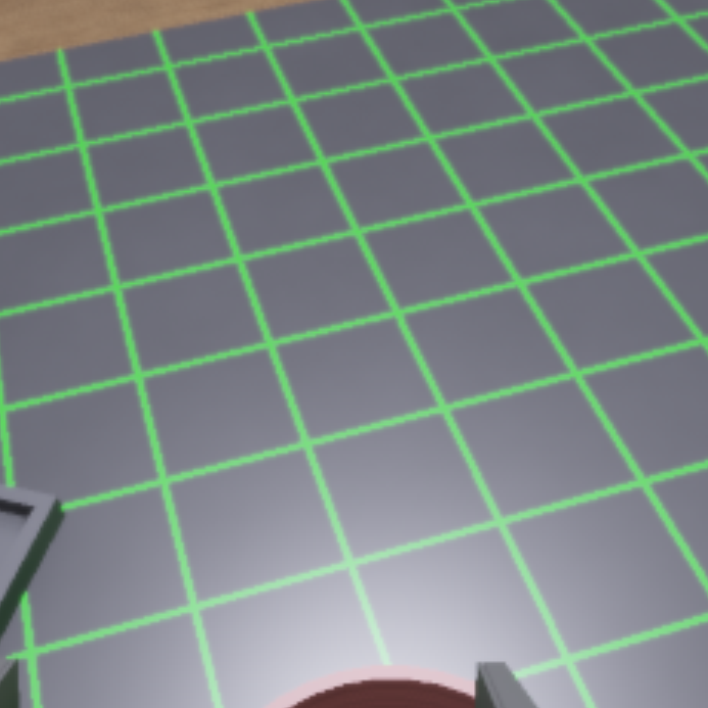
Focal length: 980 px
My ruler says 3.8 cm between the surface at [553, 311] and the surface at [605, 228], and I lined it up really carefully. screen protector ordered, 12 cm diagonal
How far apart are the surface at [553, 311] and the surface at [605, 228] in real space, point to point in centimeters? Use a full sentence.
The direct distance between the surface at [553, 311] and the surface at [605, 228] works out to 3.8 cm.
